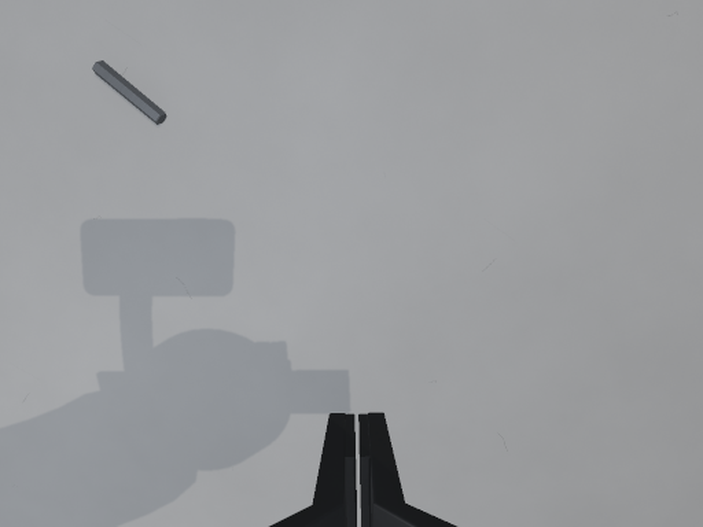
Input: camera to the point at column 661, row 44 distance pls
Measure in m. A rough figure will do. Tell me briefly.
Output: Close to 0.16 meters.
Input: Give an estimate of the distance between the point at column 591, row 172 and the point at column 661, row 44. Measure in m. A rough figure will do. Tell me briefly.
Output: ~0.05 meters
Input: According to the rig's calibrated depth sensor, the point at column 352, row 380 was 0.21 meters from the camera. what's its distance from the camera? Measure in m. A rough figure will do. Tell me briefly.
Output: 0.21 meters from the camera.
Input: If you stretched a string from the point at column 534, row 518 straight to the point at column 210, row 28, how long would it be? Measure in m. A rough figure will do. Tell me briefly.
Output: Straight line: 0.31 meters.
